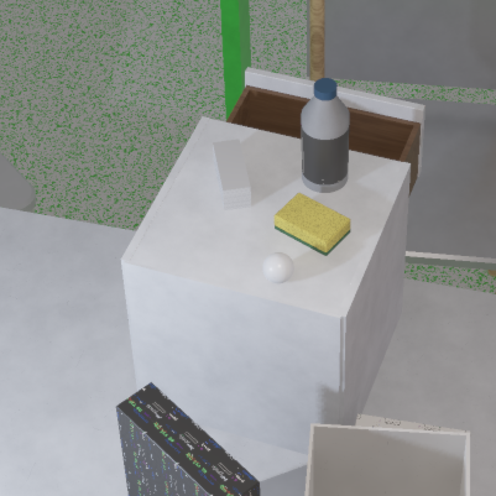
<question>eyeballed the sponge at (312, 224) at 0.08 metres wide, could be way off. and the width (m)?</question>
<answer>0.06 metres</answer>
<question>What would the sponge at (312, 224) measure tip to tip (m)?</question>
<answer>0.09 metres</answer>
